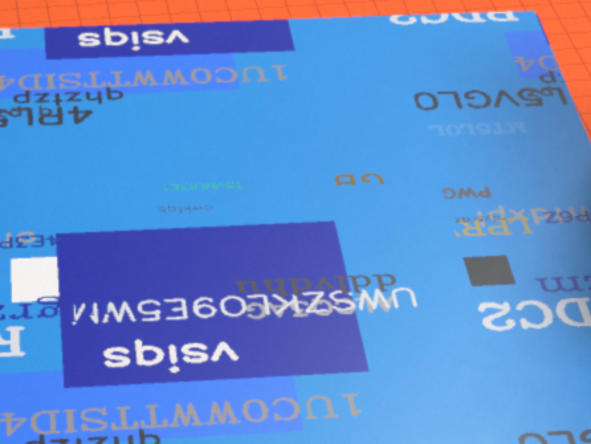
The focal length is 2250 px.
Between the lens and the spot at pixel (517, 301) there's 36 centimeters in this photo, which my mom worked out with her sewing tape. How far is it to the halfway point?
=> 18 centimeters
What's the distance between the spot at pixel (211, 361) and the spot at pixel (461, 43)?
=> 10.8 centimeters
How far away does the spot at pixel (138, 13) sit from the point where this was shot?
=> 48.1 centimeters
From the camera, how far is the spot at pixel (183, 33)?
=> 42.7 centimeters
